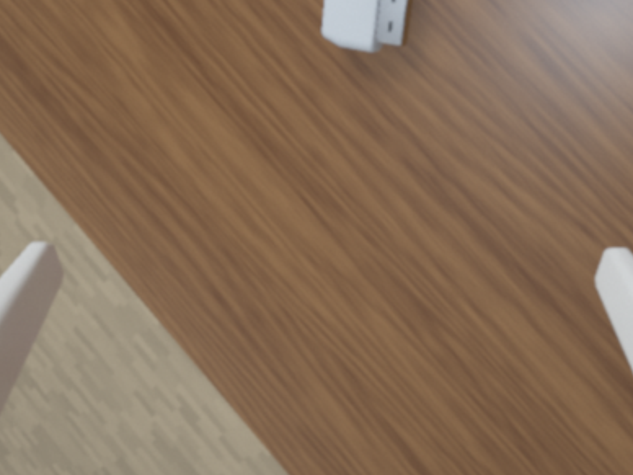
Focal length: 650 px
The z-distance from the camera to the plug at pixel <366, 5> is 18.9 cm.
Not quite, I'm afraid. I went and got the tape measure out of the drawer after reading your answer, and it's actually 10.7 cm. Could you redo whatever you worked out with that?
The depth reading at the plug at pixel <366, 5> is 10.7 cm.
